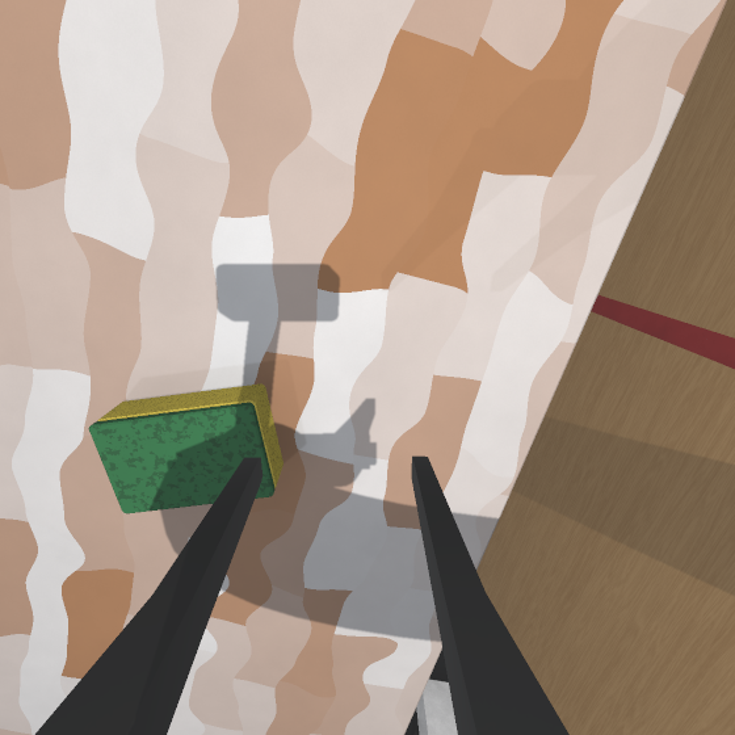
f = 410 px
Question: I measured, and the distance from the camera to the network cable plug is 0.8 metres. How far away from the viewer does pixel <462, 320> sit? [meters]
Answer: 0.24

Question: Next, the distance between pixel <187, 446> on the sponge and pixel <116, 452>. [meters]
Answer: 0.04

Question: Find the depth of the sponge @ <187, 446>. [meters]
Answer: 0.23

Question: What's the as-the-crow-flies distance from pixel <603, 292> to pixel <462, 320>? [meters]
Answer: 0.62

